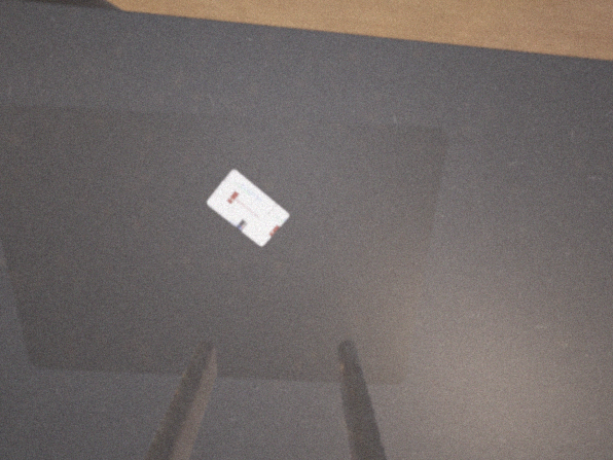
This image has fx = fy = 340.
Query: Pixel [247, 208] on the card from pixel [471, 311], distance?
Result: ~32.7 cm.
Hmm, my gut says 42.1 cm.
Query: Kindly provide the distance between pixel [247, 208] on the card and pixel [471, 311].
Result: ~32.7 cm.
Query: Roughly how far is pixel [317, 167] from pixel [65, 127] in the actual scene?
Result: ~29.1 cm.
